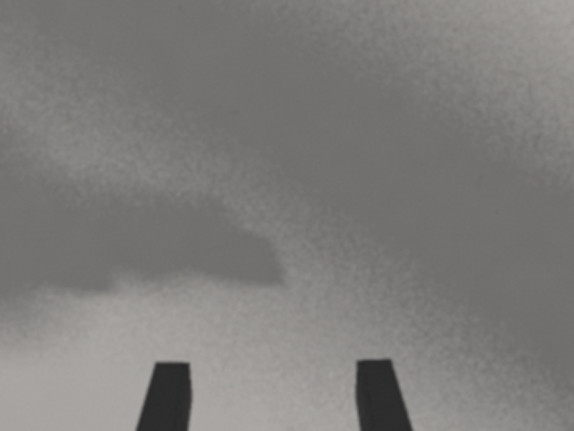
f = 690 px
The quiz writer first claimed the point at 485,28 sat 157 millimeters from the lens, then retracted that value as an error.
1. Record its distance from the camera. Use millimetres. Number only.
171
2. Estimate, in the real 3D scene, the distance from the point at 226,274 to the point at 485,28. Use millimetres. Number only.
89
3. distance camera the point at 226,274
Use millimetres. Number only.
172
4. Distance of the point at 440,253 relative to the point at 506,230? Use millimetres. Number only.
18
